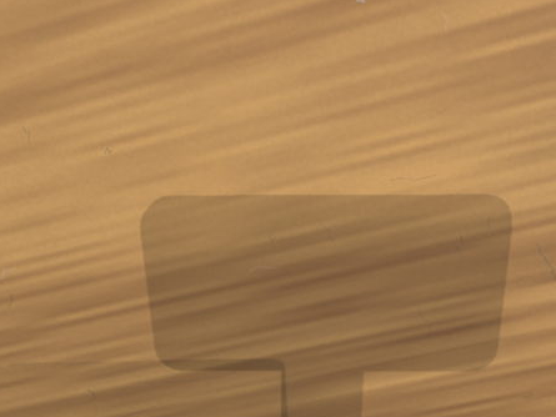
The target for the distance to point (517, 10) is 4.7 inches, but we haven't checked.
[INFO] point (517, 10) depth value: 4.3 inches
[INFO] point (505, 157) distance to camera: 4.7 inches
